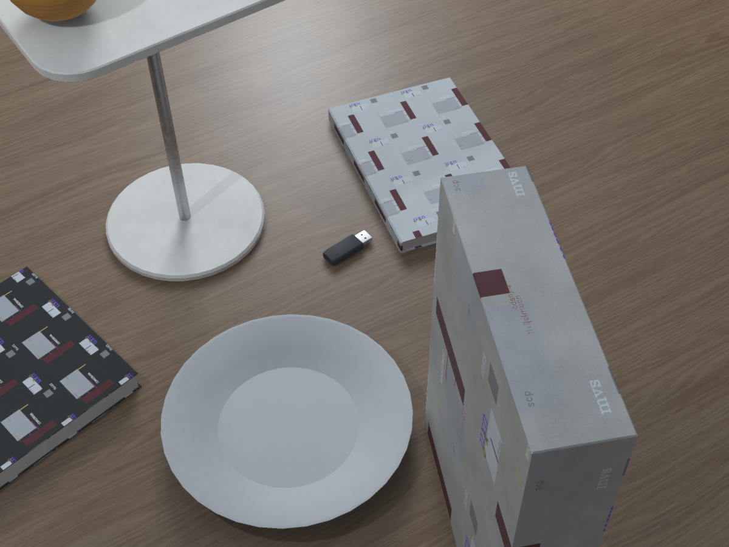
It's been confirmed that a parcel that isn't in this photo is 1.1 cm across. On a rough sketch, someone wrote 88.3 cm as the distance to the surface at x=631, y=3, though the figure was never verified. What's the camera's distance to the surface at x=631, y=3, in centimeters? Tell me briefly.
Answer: It's roughly 122.2 cm from the lens.
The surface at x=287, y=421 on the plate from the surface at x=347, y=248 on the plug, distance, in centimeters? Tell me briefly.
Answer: Roughly 18.8 cm in a straight line.
